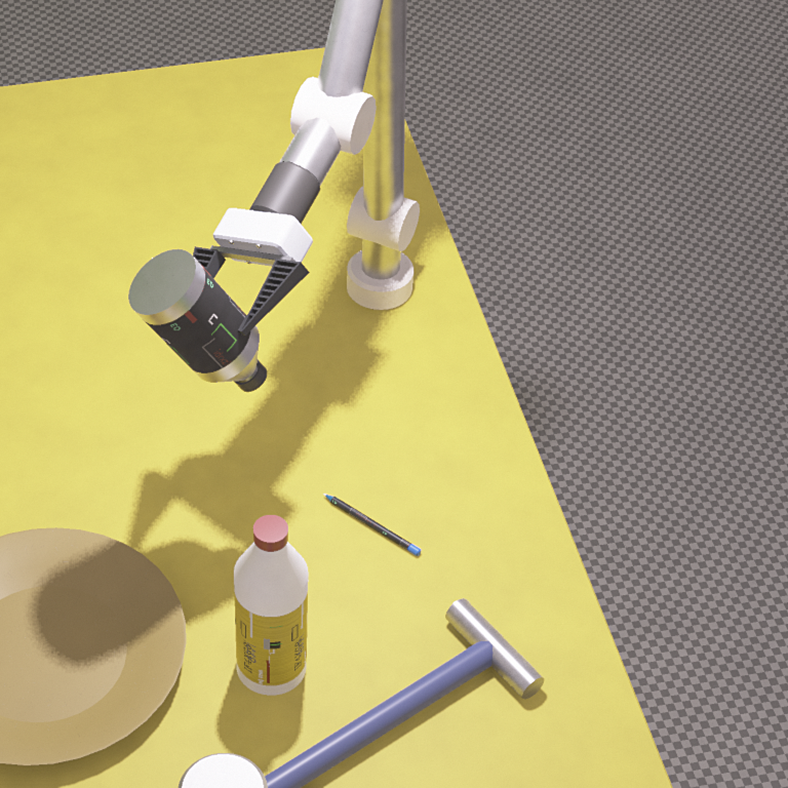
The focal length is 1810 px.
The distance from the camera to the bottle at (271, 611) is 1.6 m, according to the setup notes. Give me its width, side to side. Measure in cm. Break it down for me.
Depth = 160.0 cm, as given
Edges: (235, 605), (307, 605)
Span in pixels = 307 - 235 = 72 px
True span = depth · span in pixels / focal length = 160.0 · 72 / 1810 = 6.4 cm
